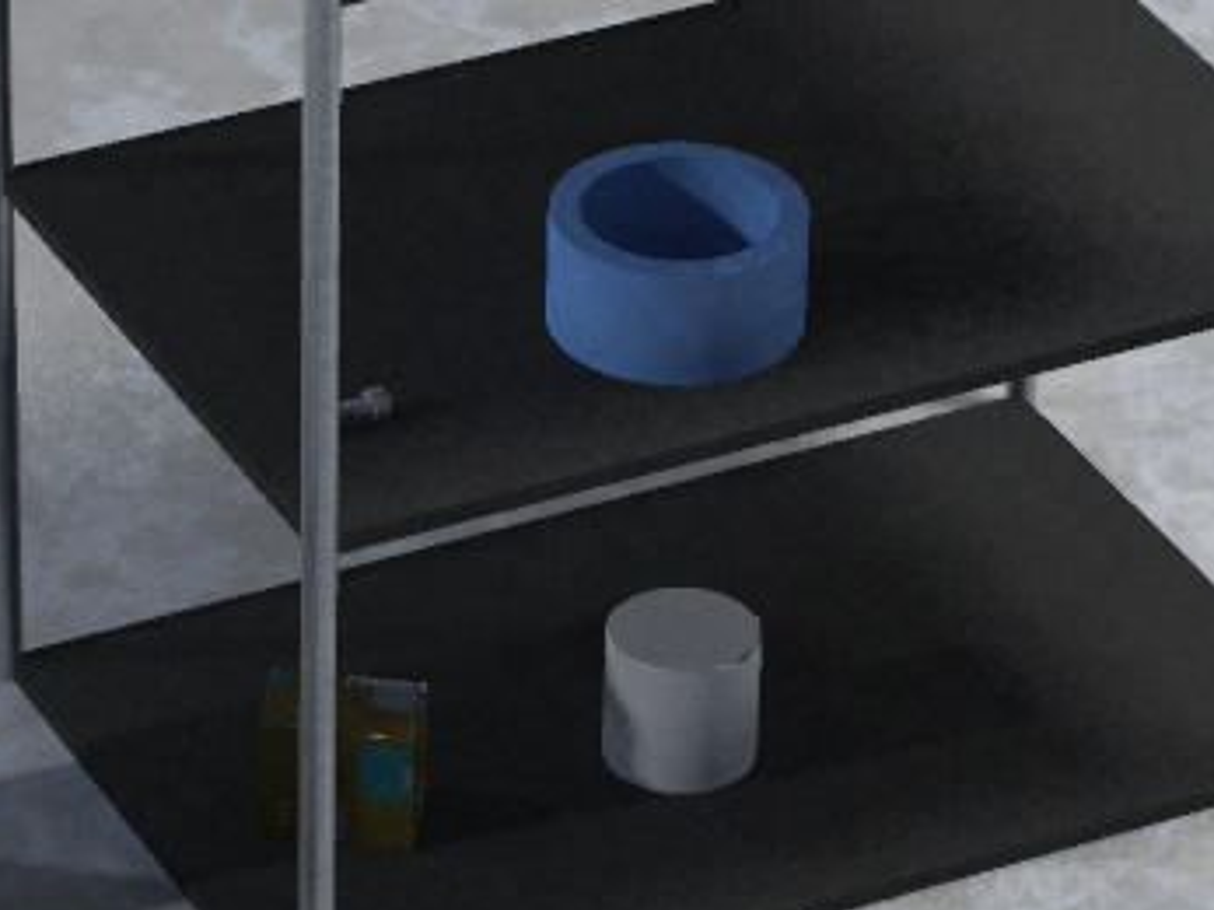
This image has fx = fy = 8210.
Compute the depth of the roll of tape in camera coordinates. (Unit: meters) 3.07
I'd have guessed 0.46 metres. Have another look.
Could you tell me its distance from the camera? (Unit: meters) 3.07
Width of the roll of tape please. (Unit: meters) 0.1
